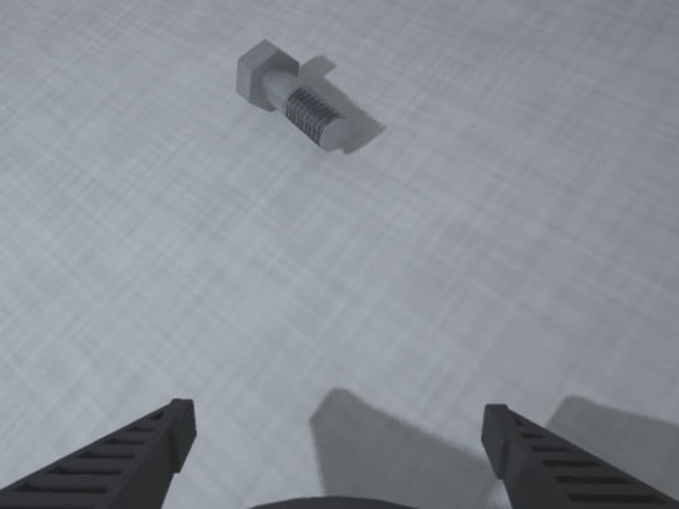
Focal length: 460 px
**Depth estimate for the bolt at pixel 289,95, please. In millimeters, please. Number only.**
230

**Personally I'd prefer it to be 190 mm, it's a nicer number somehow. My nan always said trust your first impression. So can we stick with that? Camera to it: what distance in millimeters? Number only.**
230

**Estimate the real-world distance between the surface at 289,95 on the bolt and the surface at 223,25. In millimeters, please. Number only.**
109

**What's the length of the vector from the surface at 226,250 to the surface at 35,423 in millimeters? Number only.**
117

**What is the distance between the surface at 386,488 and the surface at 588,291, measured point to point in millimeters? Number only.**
114

